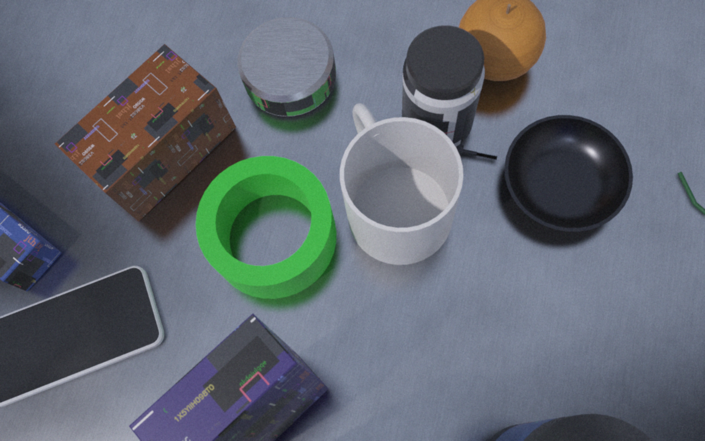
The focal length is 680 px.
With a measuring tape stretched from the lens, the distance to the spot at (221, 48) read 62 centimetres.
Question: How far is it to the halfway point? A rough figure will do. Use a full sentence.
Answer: That comes to 31 centimetres.

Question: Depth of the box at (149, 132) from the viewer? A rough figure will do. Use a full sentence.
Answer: The box at (149, 132) is at a depth of 52 centimetres.

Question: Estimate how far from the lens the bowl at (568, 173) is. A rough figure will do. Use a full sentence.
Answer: Along the camera's viewing axis, the bowl at (568, 173) is 56 centimetres out.

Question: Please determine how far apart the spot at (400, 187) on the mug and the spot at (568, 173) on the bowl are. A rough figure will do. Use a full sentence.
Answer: In the real scene, the spot at (400, 187) on the mug and the spot at (568, 173) on the bowl are separated by 14 centimetres, point to point.

